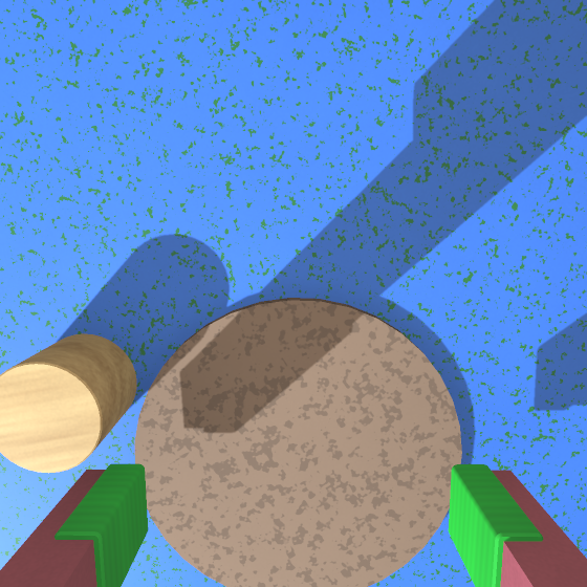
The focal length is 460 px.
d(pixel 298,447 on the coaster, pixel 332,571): 1.8 inches
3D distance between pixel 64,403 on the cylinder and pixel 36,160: 2.7 inches
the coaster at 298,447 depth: 5.5 inches
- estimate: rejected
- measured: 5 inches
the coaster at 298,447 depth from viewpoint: 5 inches
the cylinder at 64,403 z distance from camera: 4 inches
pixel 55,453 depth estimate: 4.1 inches
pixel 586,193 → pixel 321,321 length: 3 inches
